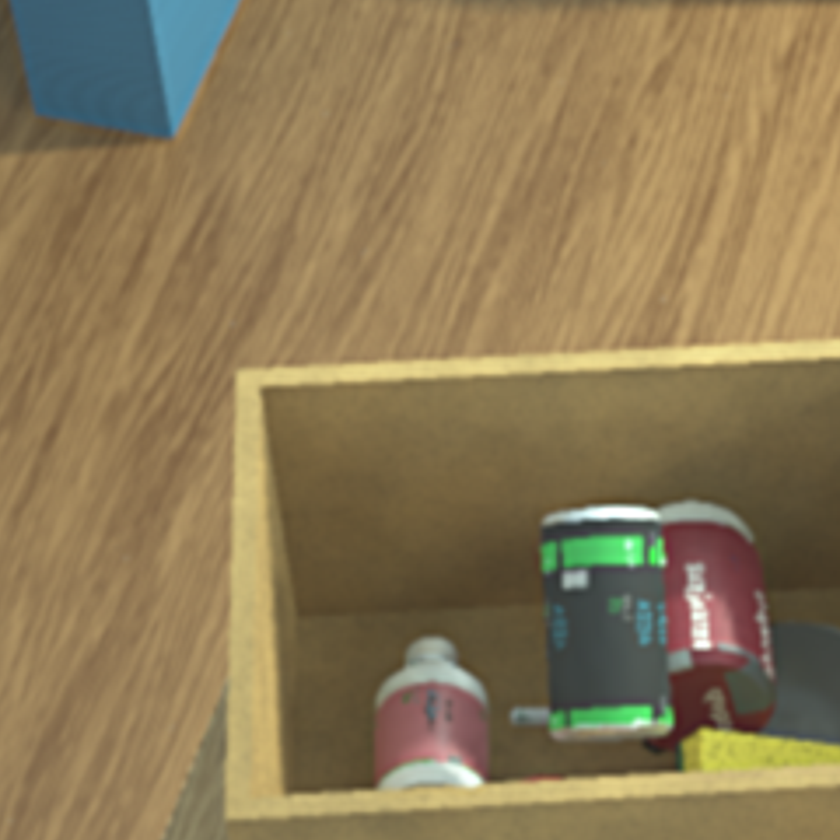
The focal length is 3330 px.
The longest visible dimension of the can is 0.12 m.
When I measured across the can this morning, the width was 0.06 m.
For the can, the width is 0.06 m.
